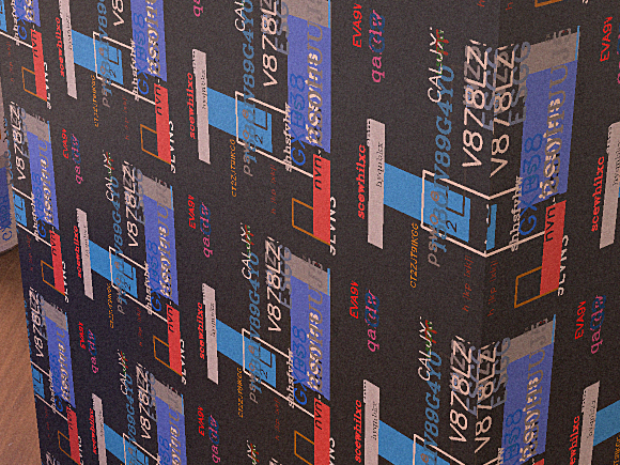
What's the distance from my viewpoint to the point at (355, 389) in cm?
28.4 cm, roughly.

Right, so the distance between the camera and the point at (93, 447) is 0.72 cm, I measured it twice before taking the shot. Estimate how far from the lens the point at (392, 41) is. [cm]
Looks like 24.6 cm.

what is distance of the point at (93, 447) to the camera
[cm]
About 39.4 cm, going by the photo. Is 0.72 cm a typo?

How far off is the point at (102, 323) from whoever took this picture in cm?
Roughly 36.7 cm.

